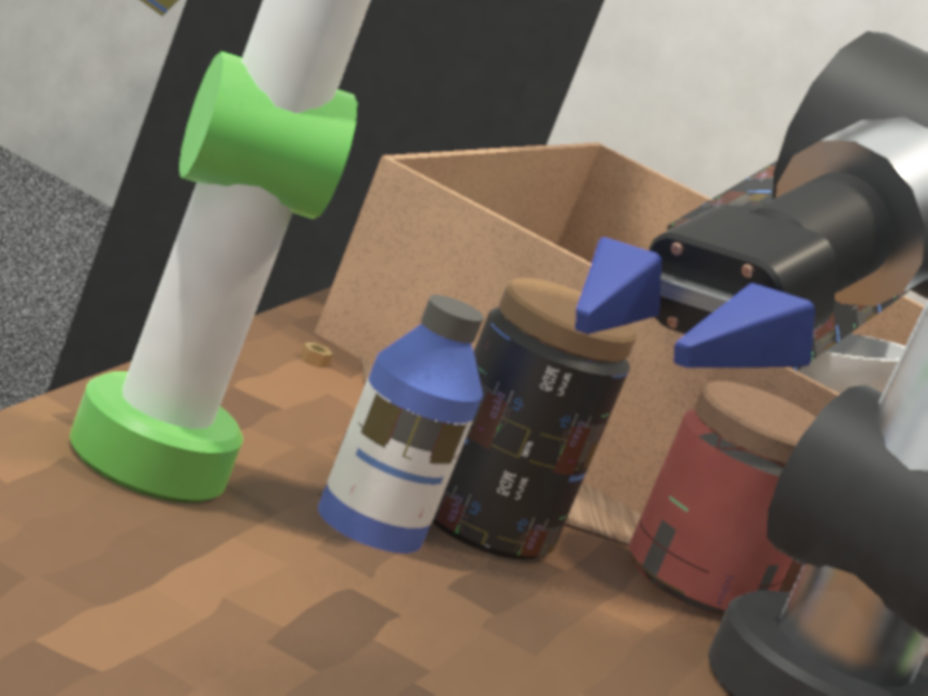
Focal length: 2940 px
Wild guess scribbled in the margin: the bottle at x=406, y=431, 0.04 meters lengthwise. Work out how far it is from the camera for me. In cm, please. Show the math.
Physical size ≈ 13.4 cm
Edges: (362, 543), (459, 301)
Apparent size = √((459 - 362)² + (543 - 301)²) = 261 px
Depth = focal length · physical size / apparent size = 2940 · 13.4 / 261 = 150.9 cm
